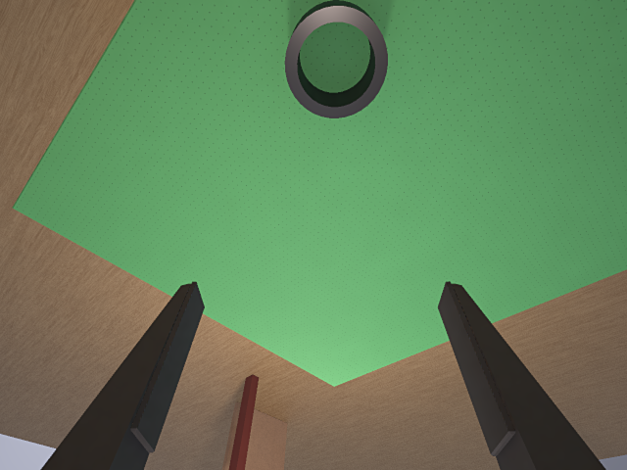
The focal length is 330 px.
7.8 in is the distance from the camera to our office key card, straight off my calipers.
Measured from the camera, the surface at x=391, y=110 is 16 in away.
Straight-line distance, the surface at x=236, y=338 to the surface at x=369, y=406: 50 in.
